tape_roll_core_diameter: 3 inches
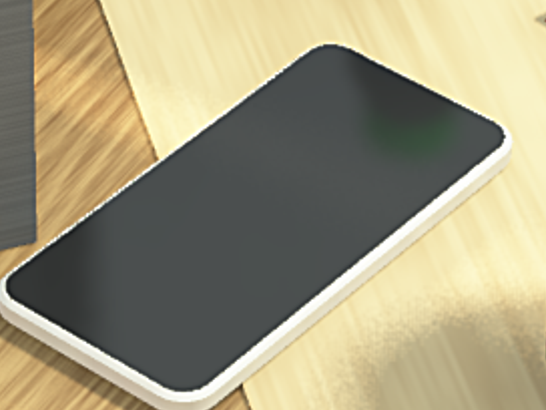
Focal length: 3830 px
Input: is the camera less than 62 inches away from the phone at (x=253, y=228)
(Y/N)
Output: Y.
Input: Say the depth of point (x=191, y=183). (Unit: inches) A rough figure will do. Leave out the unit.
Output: 43
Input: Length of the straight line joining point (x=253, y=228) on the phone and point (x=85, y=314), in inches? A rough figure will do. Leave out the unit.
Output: 2
